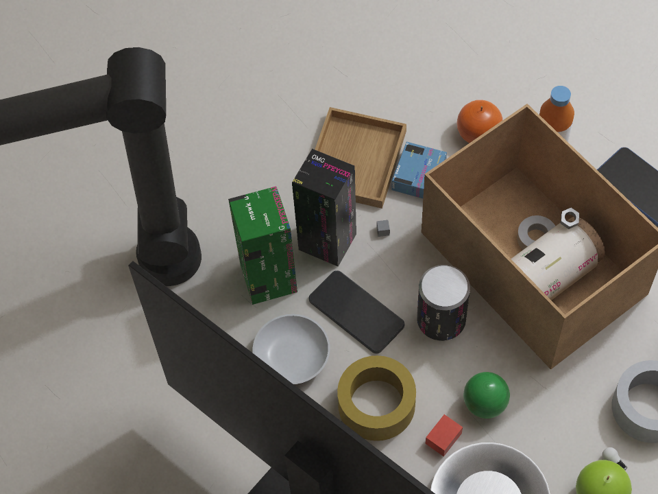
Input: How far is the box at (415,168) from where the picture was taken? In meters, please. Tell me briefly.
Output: 2.13m.
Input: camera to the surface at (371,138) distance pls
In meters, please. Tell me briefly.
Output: The surface at (371,138) sits about 2.2m away.
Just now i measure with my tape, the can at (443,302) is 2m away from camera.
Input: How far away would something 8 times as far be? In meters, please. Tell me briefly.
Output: That comes to 16m.
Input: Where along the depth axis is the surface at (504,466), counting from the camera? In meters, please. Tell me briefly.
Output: 1.98m.
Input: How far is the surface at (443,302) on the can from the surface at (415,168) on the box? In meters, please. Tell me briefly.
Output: Straight line: 0.3m.
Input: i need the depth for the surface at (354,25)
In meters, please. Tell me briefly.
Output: 2.4m.
